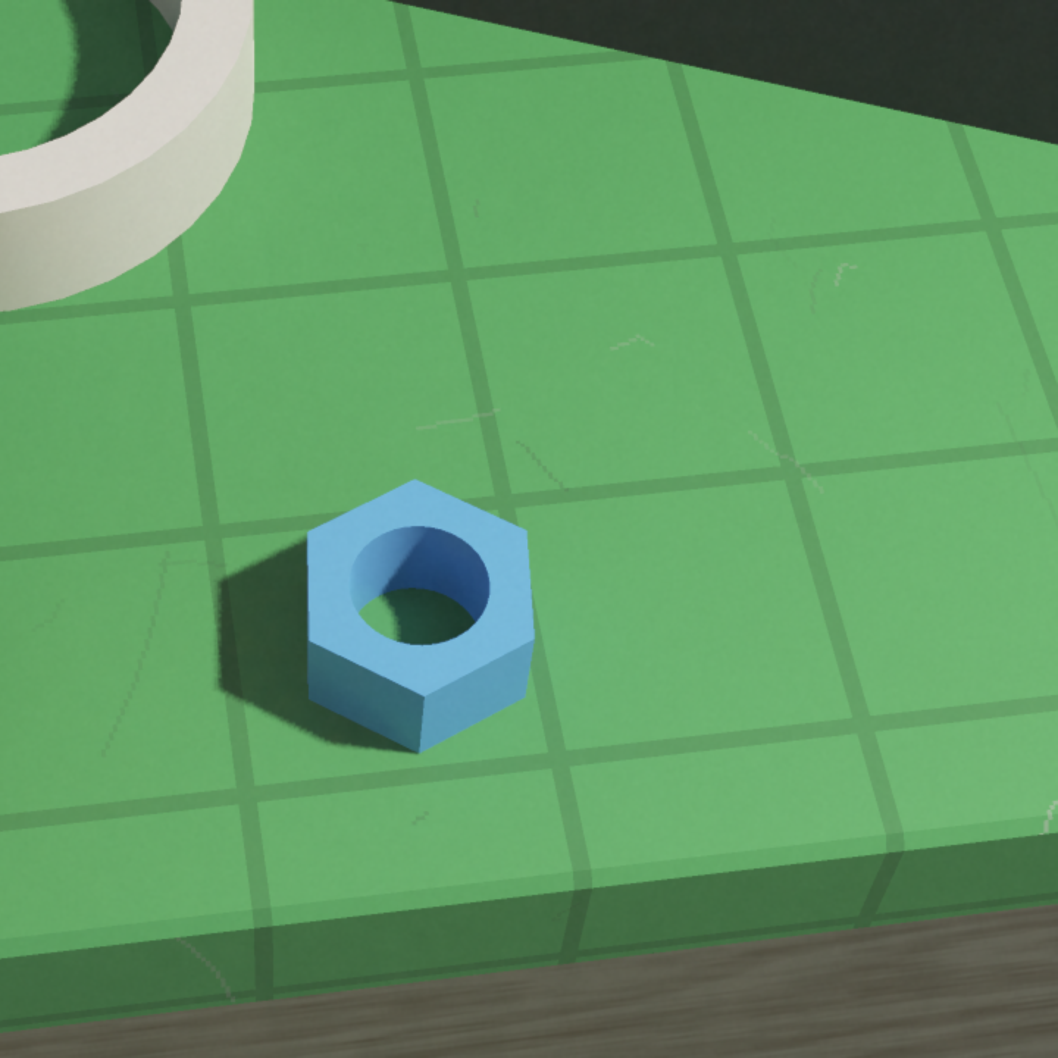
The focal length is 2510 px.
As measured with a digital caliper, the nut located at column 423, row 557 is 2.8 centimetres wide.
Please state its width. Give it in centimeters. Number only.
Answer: 2.8
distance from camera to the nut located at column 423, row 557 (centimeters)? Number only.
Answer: 32.6
